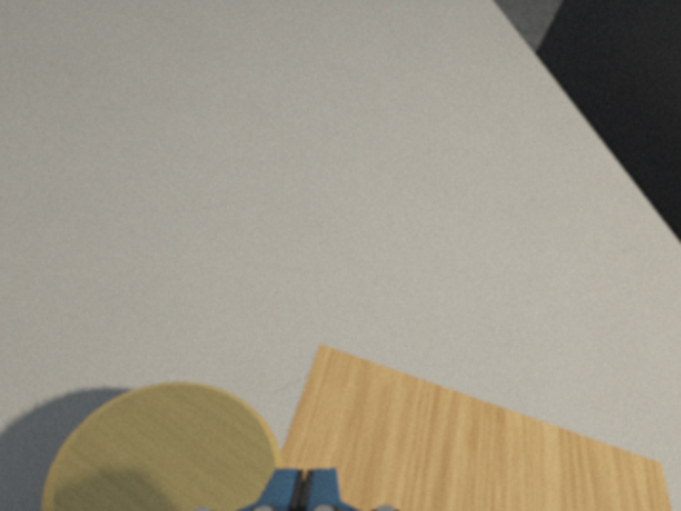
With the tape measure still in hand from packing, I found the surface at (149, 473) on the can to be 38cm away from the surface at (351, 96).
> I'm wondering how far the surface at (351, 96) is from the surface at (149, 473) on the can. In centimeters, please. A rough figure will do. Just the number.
38
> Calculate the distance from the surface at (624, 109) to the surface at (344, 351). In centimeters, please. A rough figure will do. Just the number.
65
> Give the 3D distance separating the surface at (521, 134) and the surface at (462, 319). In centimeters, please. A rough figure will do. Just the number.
28
